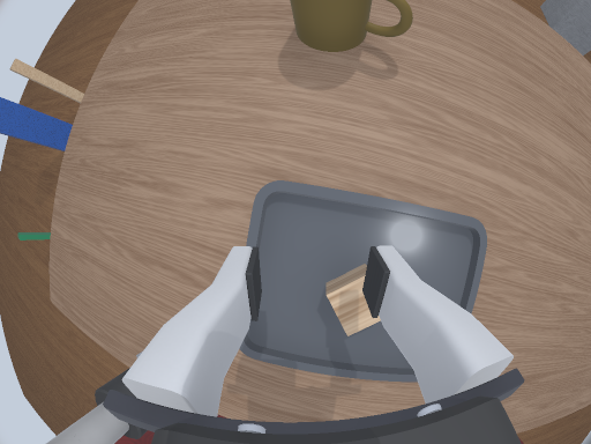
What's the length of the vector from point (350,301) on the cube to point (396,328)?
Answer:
6.9 cm
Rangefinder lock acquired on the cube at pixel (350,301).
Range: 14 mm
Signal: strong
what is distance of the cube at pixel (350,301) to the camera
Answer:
It looks closer to 14.3 cm, so I'd double-check that 14 mm.
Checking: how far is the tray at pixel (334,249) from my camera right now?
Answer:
17.7 cm
